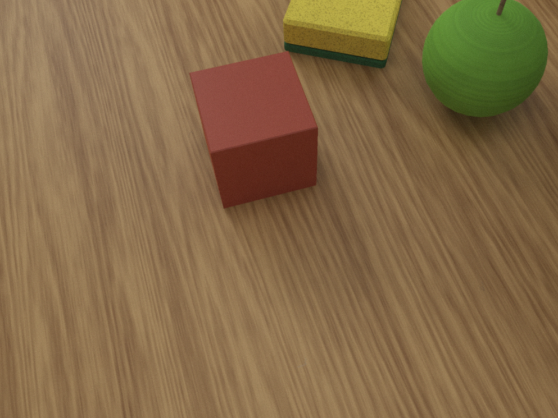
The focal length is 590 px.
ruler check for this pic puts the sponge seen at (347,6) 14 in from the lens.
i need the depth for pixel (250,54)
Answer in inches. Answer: 14.7 in.
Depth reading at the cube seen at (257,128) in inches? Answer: 11 in.
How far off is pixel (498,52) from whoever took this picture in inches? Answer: 11.5 in.
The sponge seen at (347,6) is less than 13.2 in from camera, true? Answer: No.
